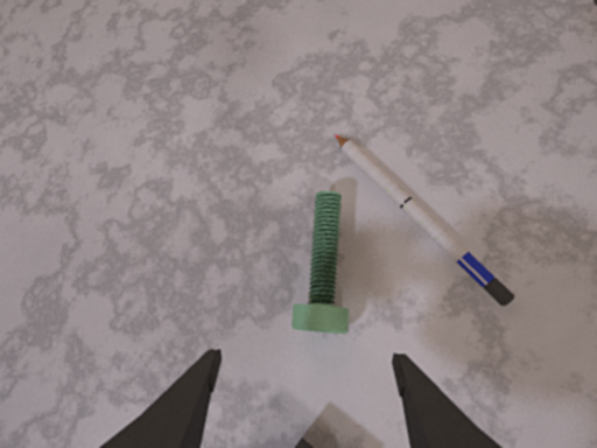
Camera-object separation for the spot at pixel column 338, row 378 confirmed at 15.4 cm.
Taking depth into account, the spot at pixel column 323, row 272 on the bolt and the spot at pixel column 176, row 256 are 7.7 cm apart.
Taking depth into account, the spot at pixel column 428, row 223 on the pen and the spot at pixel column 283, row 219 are 6.5 cm apart.
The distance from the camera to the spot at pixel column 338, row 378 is 15.4 cm.
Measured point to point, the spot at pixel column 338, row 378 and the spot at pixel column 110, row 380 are 10.6 cm apart.
